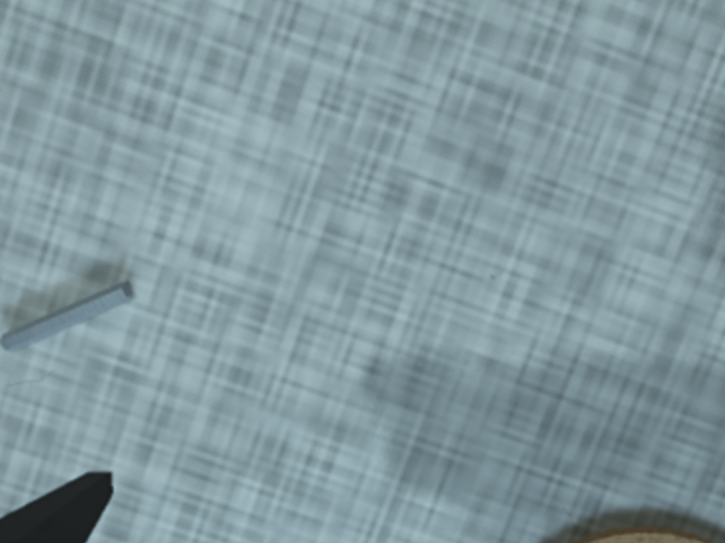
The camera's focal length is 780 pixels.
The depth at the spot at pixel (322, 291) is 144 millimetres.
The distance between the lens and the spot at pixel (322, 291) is 144 millimetres.
